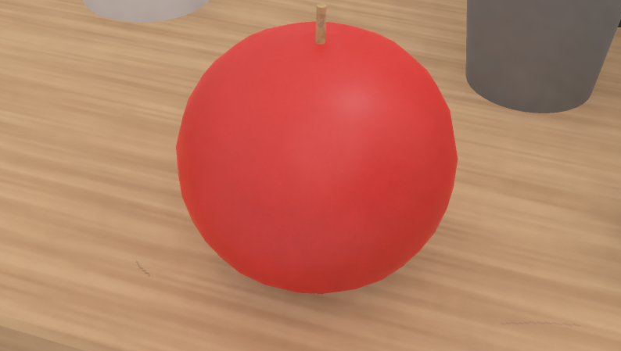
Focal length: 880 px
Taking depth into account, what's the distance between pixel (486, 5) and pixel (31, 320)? 19 cm
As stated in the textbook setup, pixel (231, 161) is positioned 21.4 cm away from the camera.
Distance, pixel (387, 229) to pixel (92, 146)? 13.6 cm
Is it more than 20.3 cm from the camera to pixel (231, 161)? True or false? true
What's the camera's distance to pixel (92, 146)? 31.1 cm
